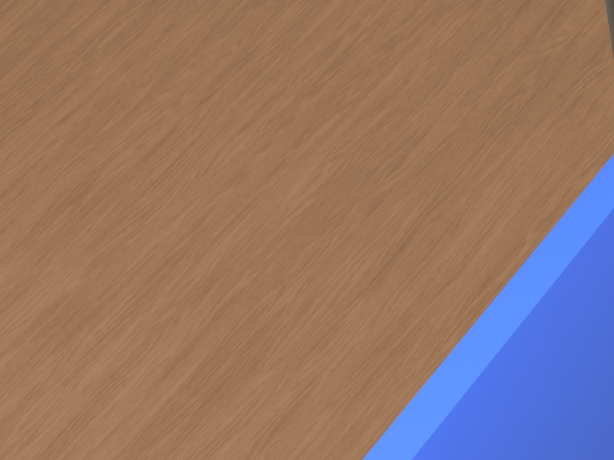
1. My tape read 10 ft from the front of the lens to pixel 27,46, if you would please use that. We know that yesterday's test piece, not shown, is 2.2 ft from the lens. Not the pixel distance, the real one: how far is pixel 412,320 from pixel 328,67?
1.4 ft.
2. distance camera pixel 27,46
10 ft.
